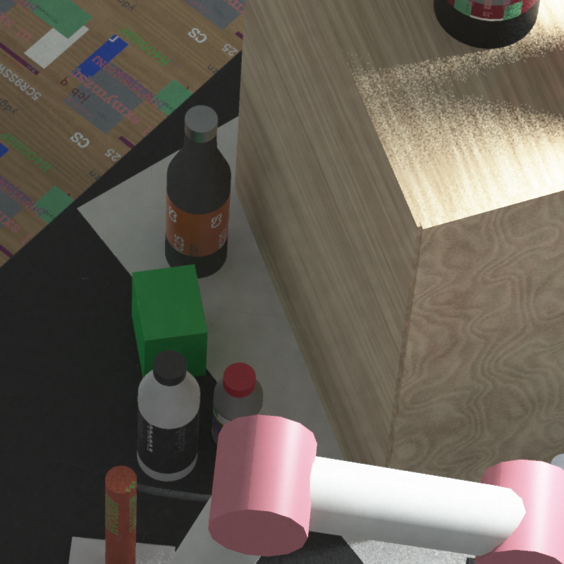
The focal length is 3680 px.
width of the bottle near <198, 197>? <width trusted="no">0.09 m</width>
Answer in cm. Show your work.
Depth ≈ 343.1 cm
Edges: (166, 190), (230, 193)
Span in the image = √((230 − 166)² + (193 − 190)²) = 64 px
Real span = depth × span in the image / focal length = 343.1 × 64 / 3680 = 6.0 cm
